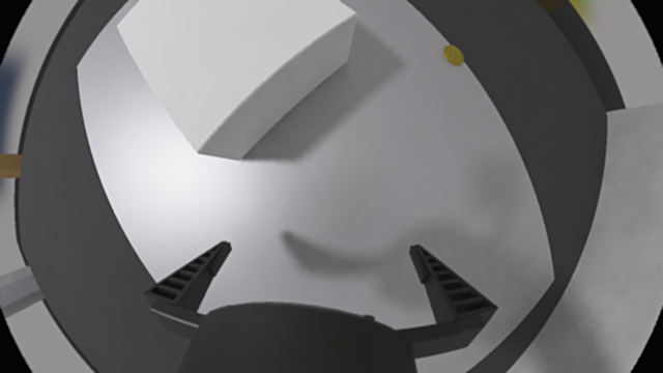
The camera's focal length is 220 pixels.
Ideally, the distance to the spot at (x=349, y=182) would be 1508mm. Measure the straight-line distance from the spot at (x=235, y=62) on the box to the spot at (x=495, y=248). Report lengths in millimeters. About 232mm.
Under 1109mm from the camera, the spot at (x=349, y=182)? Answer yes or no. Yes.
